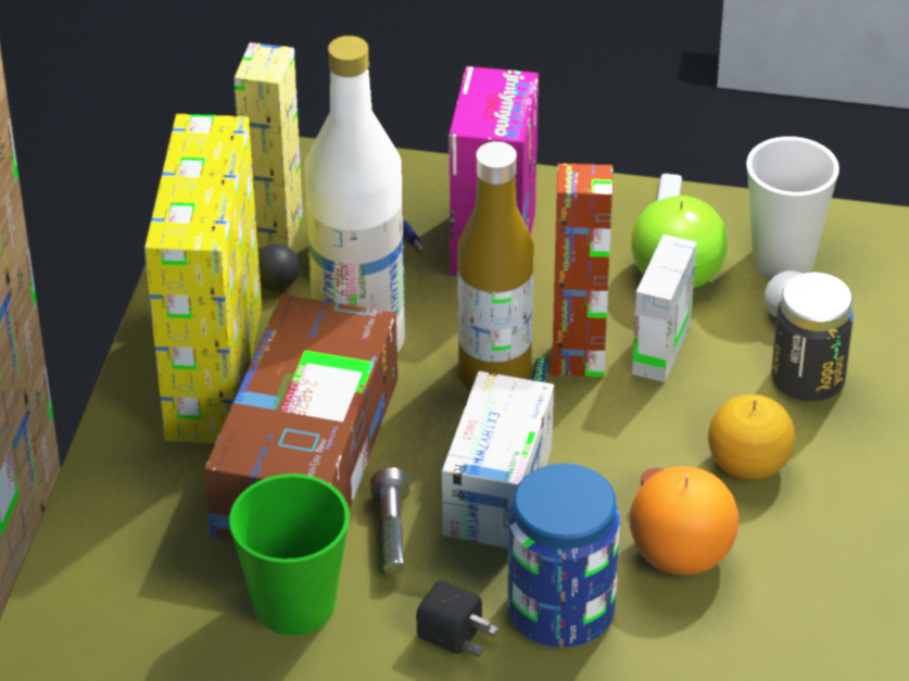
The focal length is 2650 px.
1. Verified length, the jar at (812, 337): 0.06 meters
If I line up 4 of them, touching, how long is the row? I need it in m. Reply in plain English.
That would be 0.24 meters.
